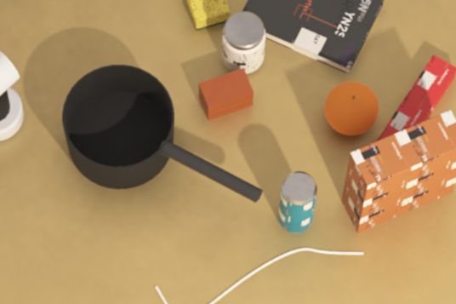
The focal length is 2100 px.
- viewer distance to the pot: 11 ft
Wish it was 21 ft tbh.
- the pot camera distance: 11 ft
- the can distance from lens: 10 ft
